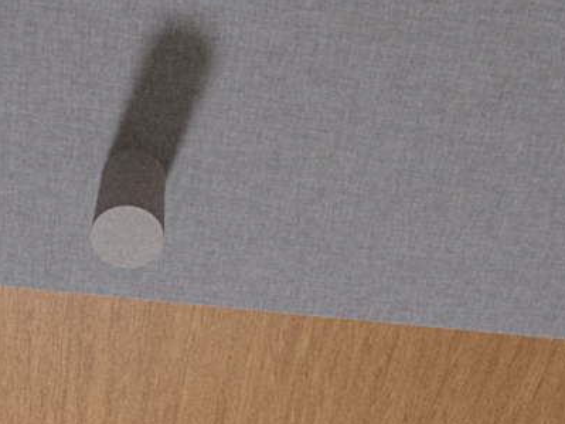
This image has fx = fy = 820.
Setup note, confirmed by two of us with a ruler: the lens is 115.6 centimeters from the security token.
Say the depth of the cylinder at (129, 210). ~34.6 centimeters
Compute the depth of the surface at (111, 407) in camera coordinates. ~152.4 centimeters
